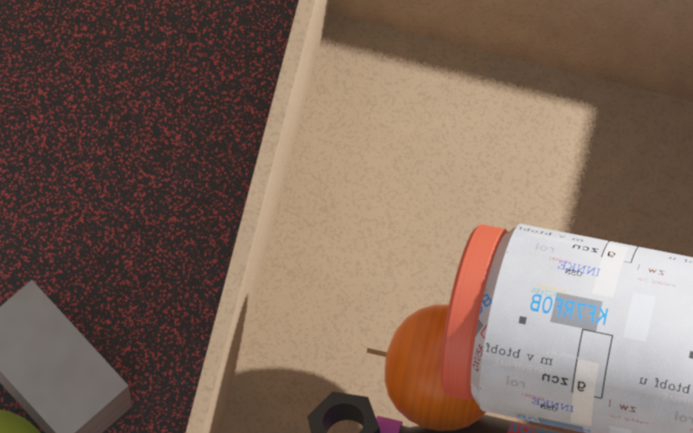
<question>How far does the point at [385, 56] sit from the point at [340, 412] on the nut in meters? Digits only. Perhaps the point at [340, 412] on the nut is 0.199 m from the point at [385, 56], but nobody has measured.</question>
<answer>0.222</answer>
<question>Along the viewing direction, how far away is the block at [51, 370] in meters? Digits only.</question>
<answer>1.22</answer>
